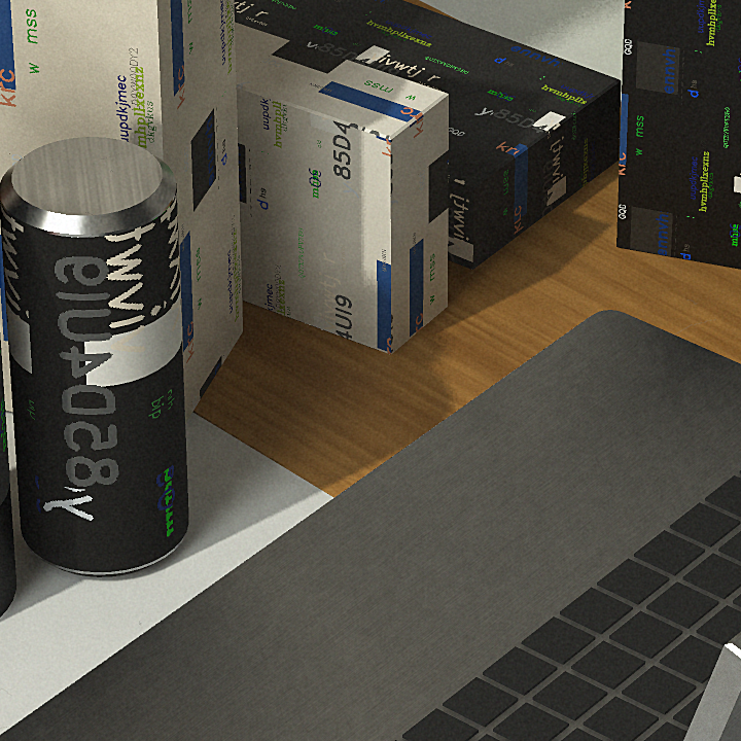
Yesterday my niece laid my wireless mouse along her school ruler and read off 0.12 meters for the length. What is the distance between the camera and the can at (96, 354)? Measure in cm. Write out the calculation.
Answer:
True size: about 14.0 cm
Endpoints: (85, 137), (103, 577)
Size in the image = sqrt((103 - 85)^2 + (577 - 137)^2) = 440 px
Focal length: about 4140 px
Depth = focal length * true size / size in the image = 4140 * 14.0 / 440 = 131.7 cm
